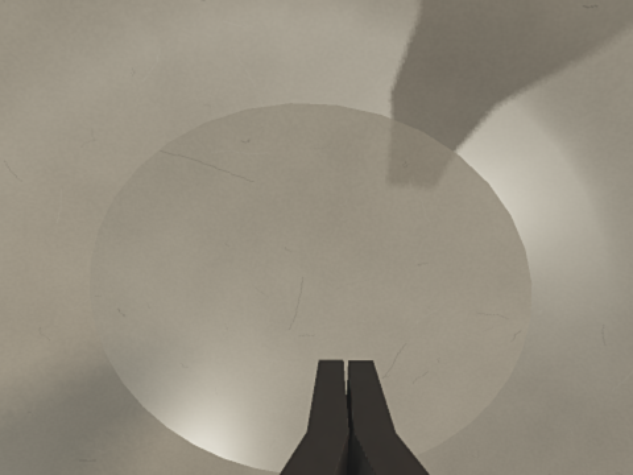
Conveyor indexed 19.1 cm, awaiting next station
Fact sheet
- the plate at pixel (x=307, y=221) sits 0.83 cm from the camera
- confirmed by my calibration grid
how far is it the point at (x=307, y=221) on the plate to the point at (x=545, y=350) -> 6.8 cm
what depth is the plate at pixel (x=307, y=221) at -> About 12.9 cm, going by the photo. Is 0.83 cm a typo?
